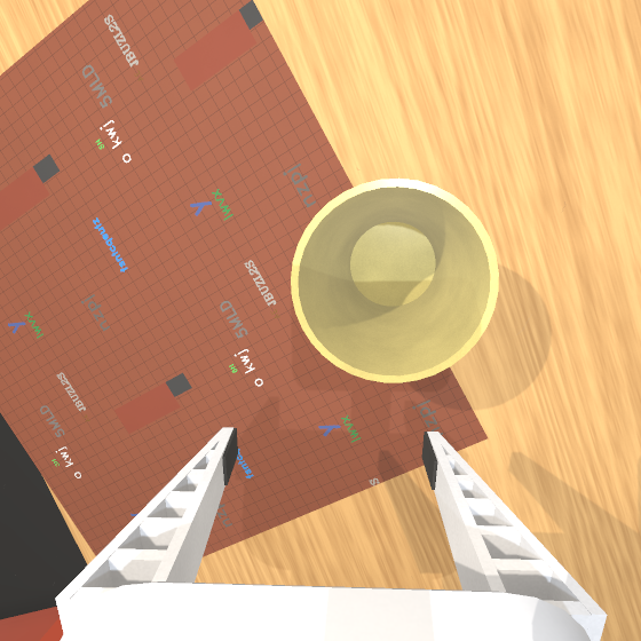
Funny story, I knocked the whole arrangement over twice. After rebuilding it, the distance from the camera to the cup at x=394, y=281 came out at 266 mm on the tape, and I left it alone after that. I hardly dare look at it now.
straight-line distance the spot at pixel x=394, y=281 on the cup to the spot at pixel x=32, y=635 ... 1585 mm.
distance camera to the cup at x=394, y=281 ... 266 mm.
